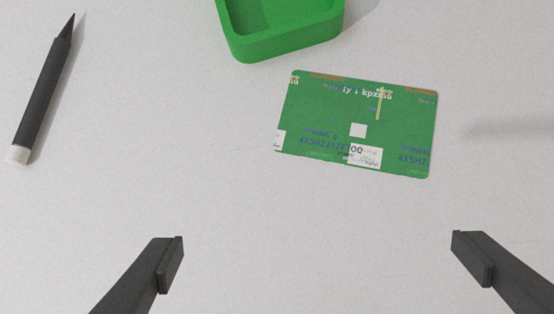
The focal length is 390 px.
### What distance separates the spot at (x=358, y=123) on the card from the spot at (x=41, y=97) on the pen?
approx. 19.4 centimetres

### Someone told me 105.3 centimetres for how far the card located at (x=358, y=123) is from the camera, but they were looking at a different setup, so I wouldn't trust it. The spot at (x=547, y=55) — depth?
approx. 22.6 centimetres

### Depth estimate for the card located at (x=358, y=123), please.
approx. 22.4 centimetres

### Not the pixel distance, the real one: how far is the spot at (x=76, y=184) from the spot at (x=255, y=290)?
approx. 12.3 centimetres

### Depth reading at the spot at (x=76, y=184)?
approx. 23.1 centimetres

